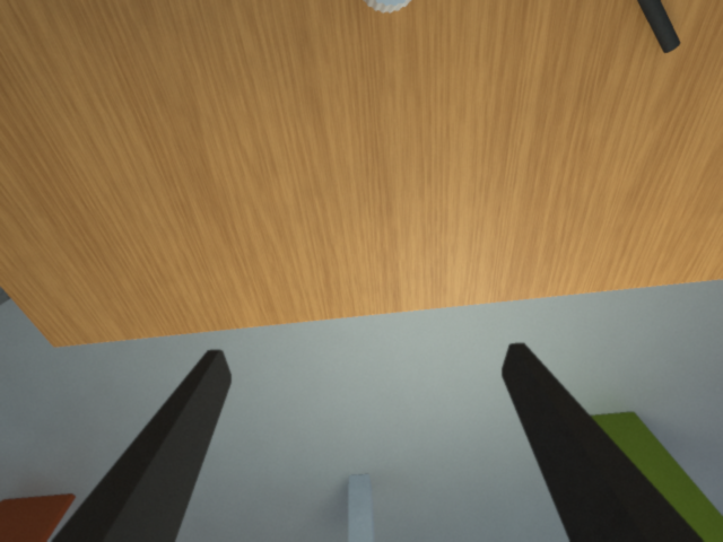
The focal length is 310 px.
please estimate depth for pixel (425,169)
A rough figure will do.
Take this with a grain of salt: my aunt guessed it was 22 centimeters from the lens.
19 centimeters
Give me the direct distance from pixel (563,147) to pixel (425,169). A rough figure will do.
8 centimeters
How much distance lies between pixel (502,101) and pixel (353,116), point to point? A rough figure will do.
8 centimeters
